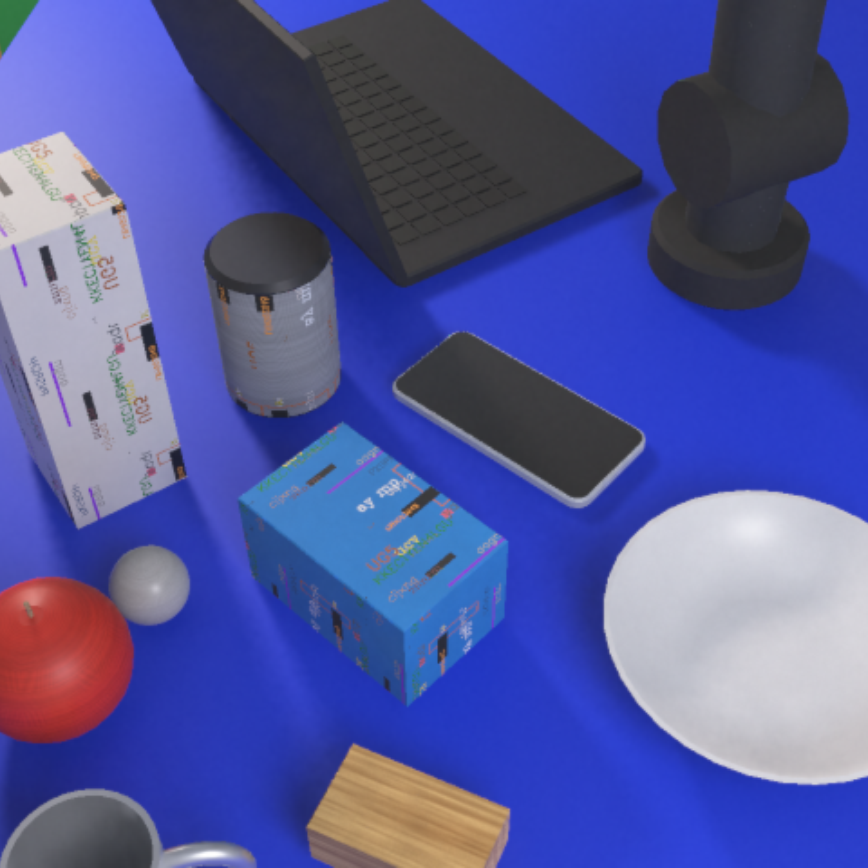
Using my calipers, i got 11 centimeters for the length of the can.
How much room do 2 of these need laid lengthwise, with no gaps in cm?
22 centimeters
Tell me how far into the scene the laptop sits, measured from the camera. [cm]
88.4 centimeters
